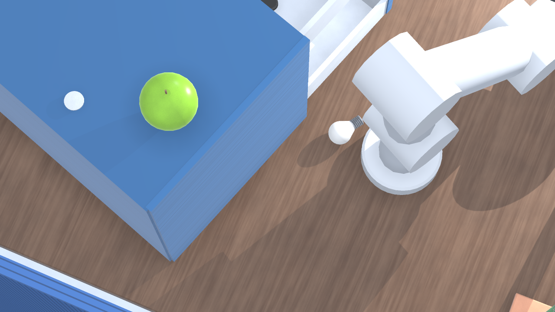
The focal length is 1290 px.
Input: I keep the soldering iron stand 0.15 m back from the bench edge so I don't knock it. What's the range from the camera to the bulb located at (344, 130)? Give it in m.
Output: 1.94
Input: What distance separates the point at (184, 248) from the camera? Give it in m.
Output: 1.92
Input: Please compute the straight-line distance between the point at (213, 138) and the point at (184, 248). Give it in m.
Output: 0.34
